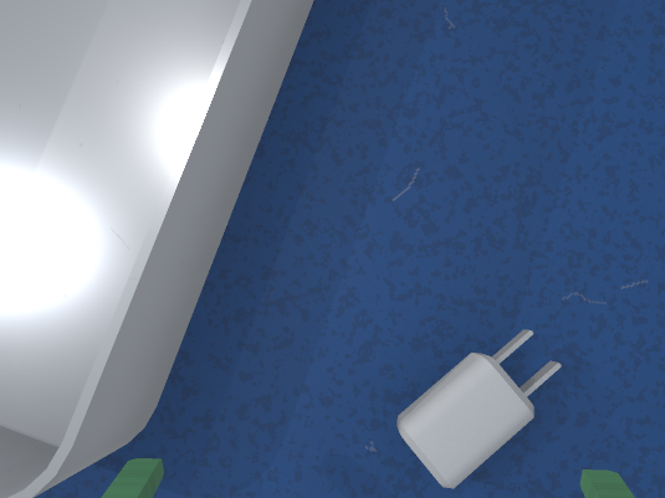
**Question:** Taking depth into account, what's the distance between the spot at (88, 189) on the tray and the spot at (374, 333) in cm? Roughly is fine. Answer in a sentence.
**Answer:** It comes to 11 centimetres.

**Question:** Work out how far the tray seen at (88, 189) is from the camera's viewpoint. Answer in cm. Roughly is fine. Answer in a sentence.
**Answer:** It's roughly 17 centimetres from the lens.

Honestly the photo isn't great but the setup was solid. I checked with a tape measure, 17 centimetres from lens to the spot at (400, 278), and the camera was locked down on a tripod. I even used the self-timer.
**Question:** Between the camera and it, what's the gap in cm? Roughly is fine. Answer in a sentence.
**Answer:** It's 17 centimetres away.

